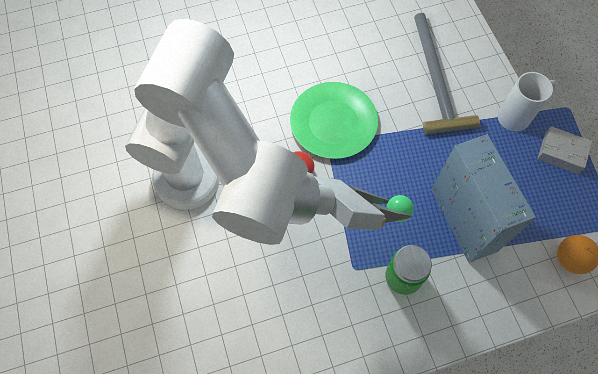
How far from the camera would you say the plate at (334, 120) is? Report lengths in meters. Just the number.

1.156

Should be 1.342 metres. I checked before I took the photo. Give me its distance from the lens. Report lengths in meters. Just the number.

1.342

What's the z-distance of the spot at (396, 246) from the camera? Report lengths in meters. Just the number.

1.221

